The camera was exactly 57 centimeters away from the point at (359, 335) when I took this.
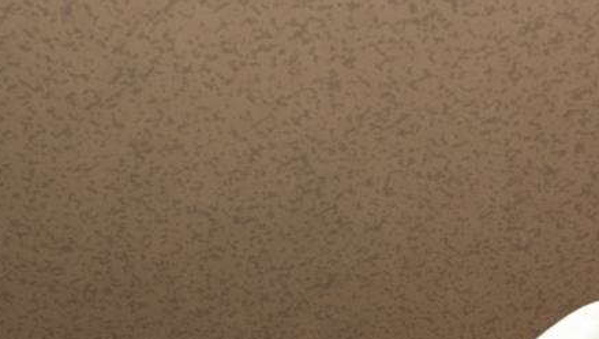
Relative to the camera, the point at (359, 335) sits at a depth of 57 centimeters.
